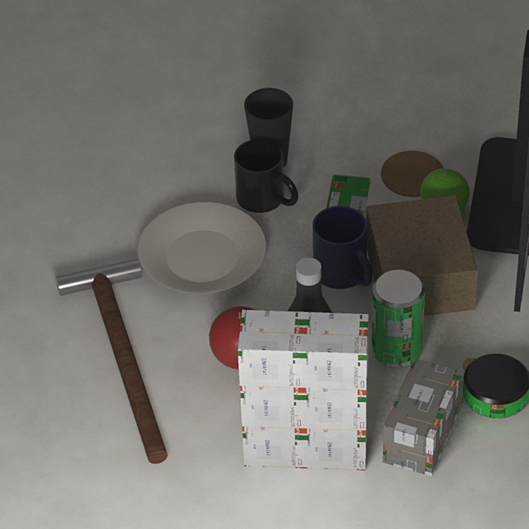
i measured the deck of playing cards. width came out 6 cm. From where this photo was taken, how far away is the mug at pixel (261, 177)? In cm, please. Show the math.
Real size ≈ 6.8 cm
Opposite edges: (235, 181), (283, 169)
Apparent size = √((283 − 235)² + (181 − 169)²) = 49 px
Focal length ≈ 2150 px
Distance from the camera = focal length × real size / apparent size = 2150 × 6.8 / 49 = 298.4 cm
